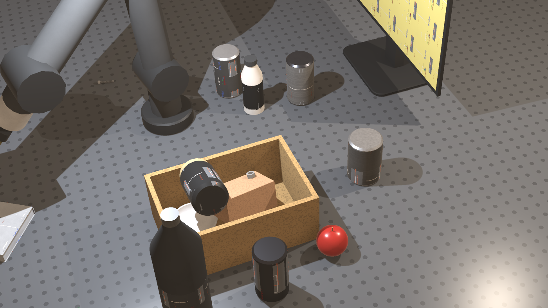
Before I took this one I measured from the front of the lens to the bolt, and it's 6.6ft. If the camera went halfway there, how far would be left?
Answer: 3.3ft
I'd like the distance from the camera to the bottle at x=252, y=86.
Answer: 6ft
